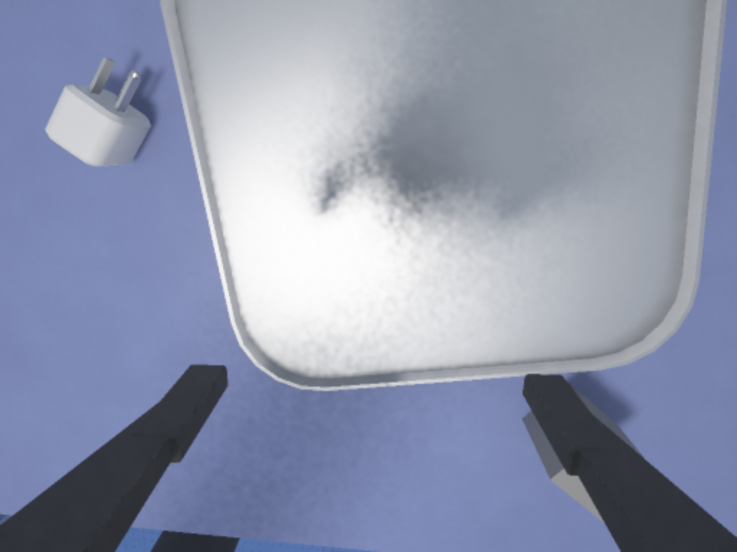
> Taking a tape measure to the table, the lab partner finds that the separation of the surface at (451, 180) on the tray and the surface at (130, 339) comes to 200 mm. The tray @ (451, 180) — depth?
214 mm from the camera.
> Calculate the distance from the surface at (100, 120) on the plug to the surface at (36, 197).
80 mm
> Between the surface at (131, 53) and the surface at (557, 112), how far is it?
It comes to 202 mm.
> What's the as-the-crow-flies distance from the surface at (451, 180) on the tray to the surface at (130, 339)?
Straight line: 200 mm.
